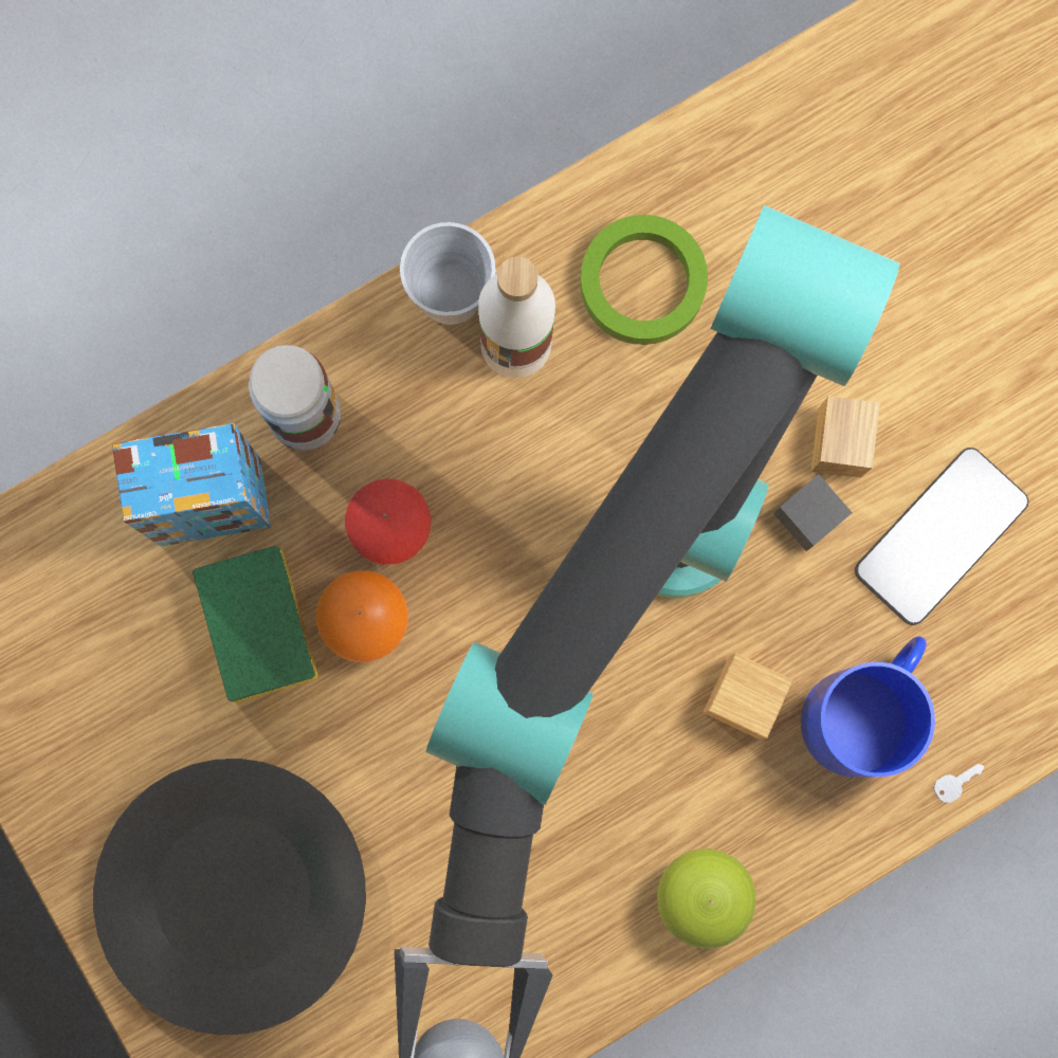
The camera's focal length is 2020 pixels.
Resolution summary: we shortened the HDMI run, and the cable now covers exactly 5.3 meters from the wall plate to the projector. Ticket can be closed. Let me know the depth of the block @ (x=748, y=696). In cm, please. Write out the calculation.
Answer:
Physical size ≈ 5.4 cm
Edge pixels: (718, 682), (779, 711)
Apparent size = sqrt((779 - 718)^2 + (711 - 682)^2) = 68 px
Distance from the camera = focal length * physical size / apparent size = 2020 * 5.4 / 68 = 160.4 cm
